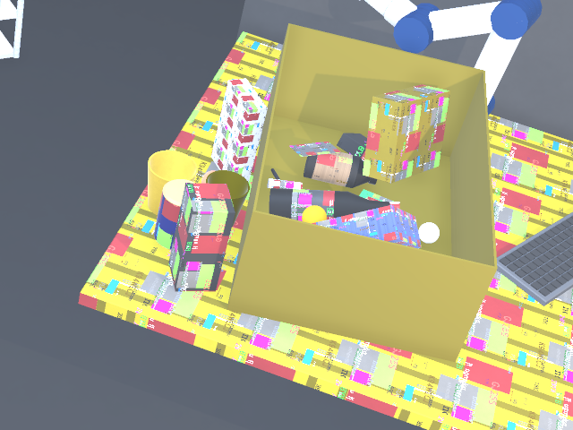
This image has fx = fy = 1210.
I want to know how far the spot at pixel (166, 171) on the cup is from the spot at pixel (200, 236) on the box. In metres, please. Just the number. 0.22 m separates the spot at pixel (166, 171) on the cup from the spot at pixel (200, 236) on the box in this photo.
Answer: 0.22
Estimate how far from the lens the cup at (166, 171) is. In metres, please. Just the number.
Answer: 1.8
